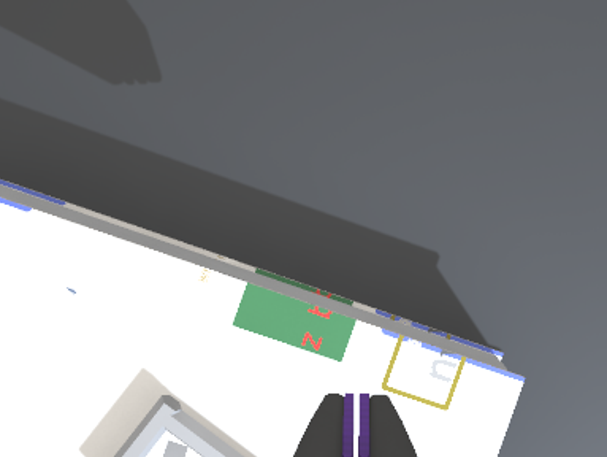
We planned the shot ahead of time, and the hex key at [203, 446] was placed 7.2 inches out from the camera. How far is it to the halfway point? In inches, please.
3.6 inches
